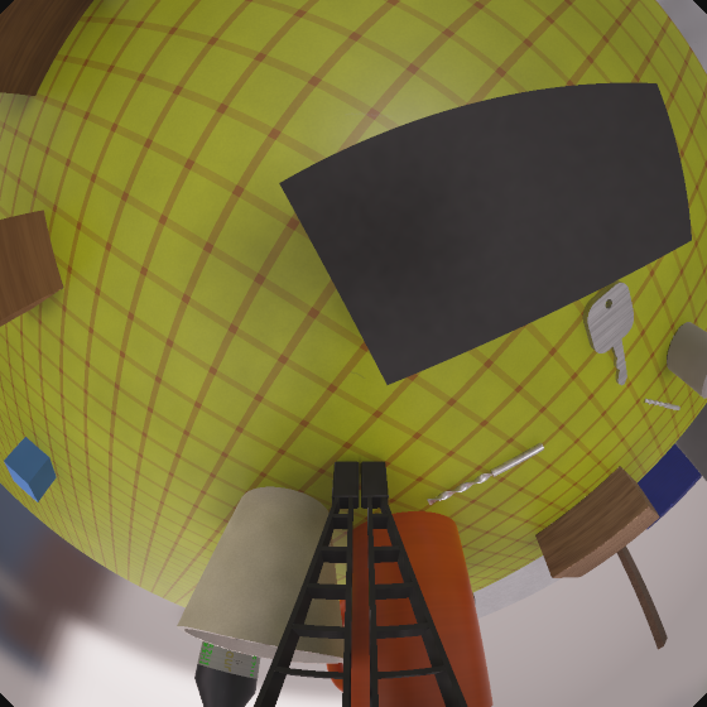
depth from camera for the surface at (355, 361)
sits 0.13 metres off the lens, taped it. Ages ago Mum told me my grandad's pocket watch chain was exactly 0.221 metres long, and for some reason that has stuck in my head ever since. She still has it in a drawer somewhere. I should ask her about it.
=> 0.13 metres
